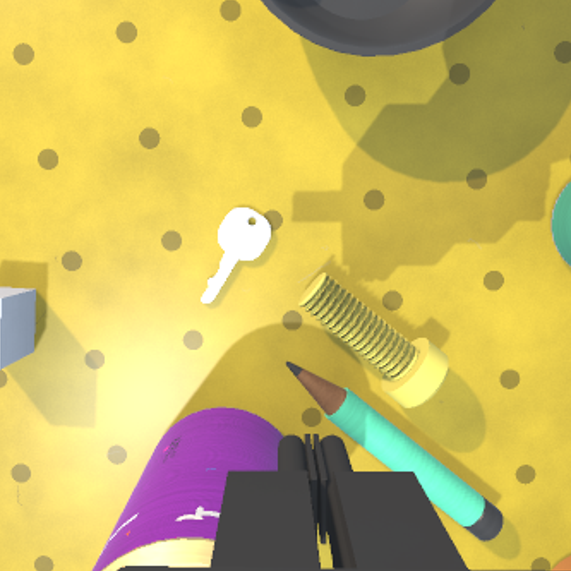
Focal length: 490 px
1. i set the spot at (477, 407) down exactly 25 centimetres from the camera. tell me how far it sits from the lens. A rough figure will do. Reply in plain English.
The depth of the spot at (477, 407) is 25 centimetres.
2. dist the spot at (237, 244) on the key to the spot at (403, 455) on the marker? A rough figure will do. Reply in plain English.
Between the spot at (237, 244) on the key and the spot at (403, 455) on the marker, the distance is 13 centimetres.
